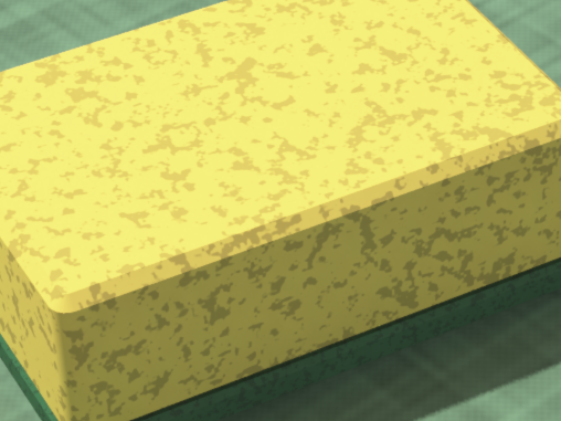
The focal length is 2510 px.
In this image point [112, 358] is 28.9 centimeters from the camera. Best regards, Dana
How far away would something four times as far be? 115.6 centimeters.
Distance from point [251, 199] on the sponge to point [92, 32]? Approx. 8.3 centimeters.
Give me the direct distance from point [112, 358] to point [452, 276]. Approx. 4.6 centimeters.
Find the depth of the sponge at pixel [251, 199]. Approx. 29.4 centimeters.
